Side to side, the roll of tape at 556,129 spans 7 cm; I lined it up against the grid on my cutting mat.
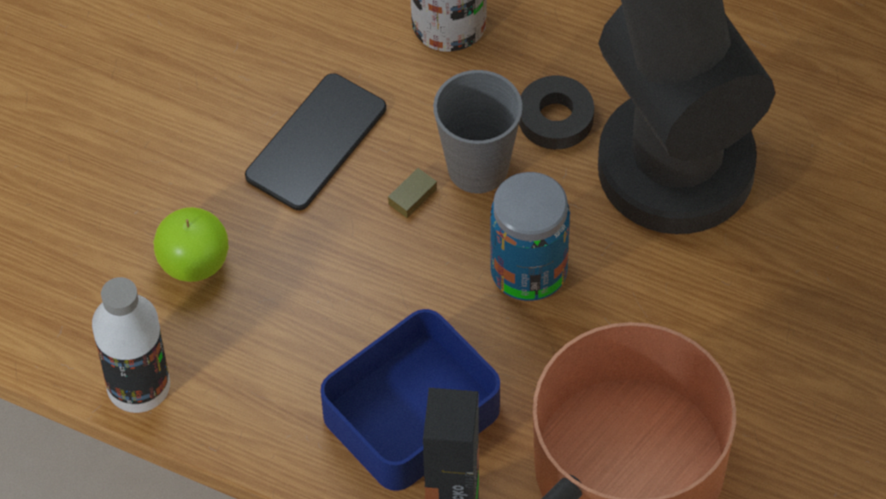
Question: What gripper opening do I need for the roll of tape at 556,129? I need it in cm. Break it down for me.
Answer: Actual size = 7.0 cm (as stated)
There's nothing to calculate: the width is 7.0 cm.
